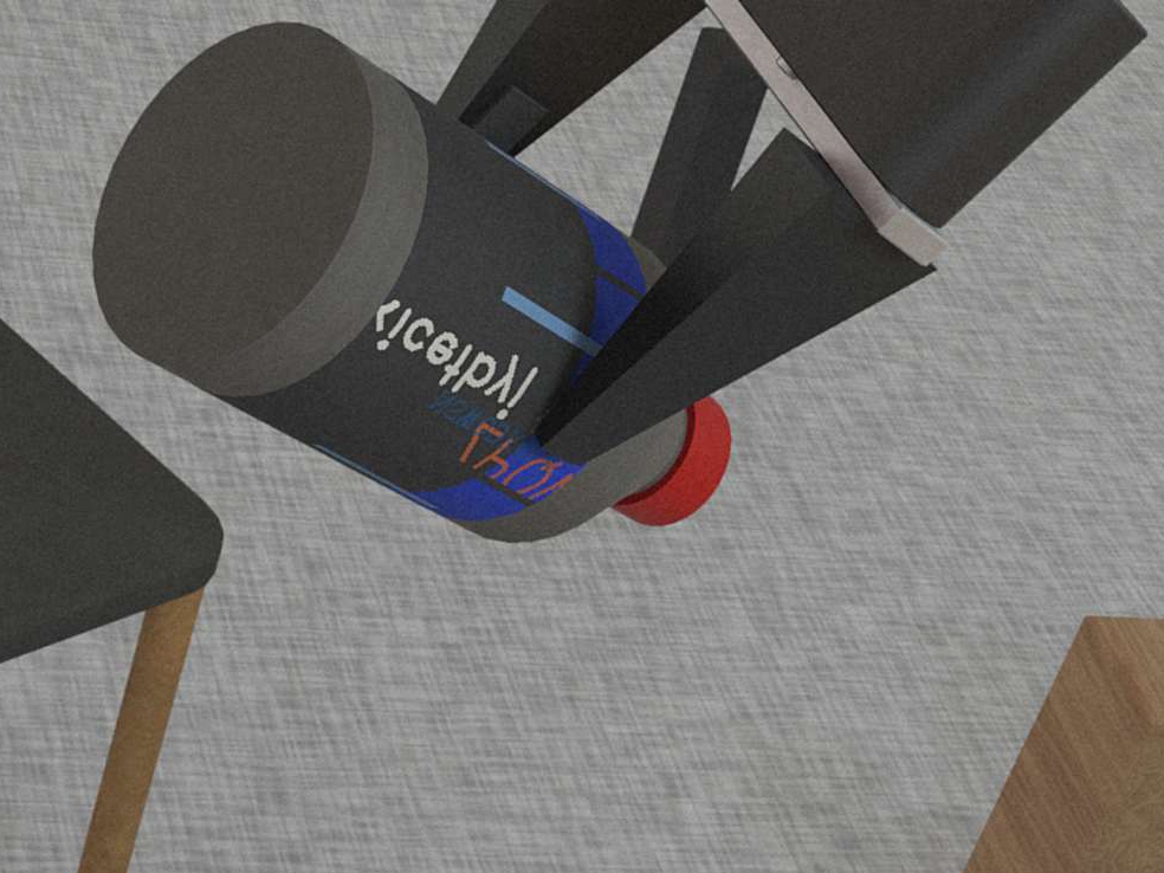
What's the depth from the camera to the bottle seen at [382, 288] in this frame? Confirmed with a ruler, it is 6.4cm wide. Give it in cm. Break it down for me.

Actual span ≈ 6.4 cm (your figure)
Opposite edges: (327, 455), (519, 163)
Apparent span = √((519 − 327)² + (455 − 163)²) = 349 px
Focal length ≈ 3190 px
Depth = focal length × actual span / apparent span = 3190 × 6.4 / 349 = 58.5 cm
